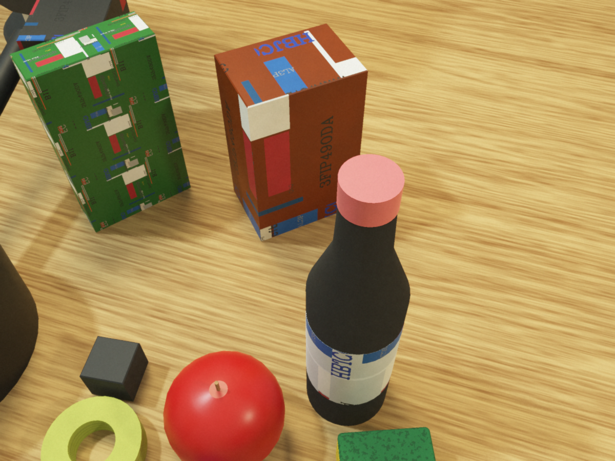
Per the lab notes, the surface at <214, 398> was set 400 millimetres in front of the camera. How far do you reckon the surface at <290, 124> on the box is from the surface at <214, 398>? 220 millimetres
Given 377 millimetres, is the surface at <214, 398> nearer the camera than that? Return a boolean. False
